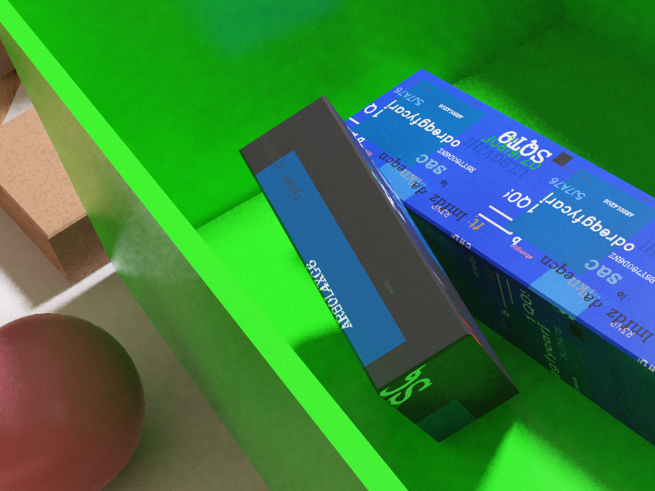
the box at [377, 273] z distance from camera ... 36 cm
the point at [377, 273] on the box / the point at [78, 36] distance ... 15 cm
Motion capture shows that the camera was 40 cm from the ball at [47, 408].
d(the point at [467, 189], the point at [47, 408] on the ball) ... 14 cm
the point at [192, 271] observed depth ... 32 cm
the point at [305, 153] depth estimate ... 38 cm
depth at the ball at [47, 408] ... 40 cm
